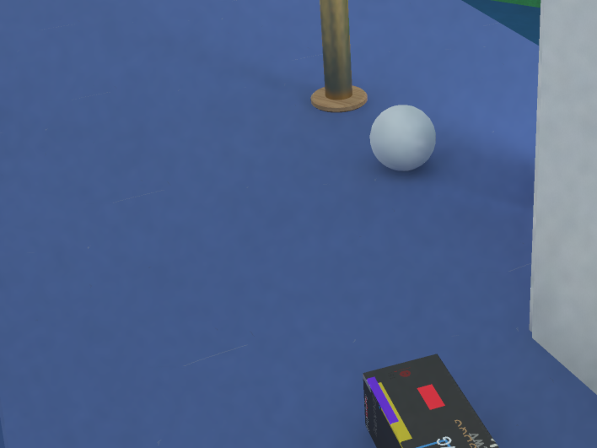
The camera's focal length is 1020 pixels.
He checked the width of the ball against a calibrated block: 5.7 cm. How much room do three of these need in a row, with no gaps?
17.1 cm.
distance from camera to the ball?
88.7 cm.
